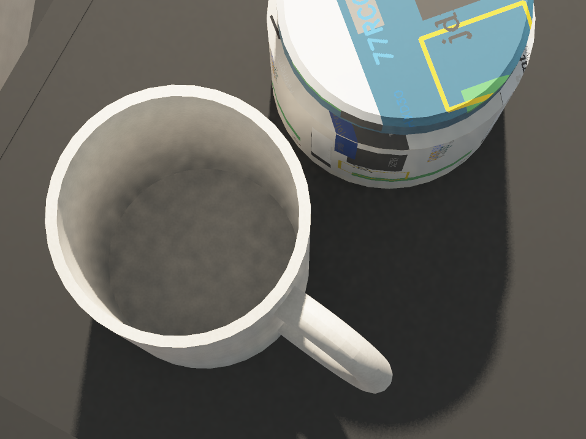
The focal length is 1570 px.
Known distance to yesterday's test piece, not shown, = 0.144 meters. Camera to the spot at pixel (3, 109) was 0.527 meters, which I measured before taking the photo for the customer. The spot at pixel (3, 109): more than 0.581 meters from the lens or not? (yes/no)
no
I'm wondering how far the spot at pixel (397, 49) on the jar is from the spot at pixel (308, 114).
0.036 meters
